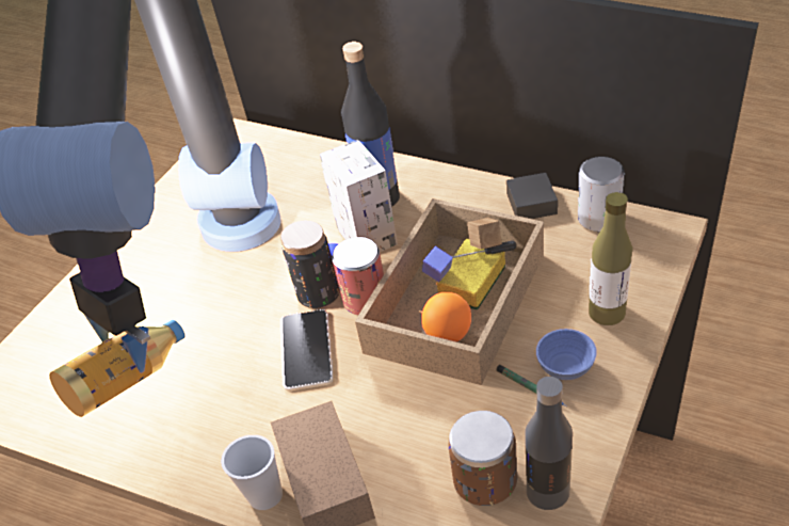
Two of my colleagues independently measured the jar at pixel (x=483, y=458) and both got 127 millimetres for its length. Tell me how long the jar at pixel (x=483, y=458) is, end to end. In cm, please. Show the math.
Actual size = 12.7 cm (your figure)
So the length is 12.7 cm.
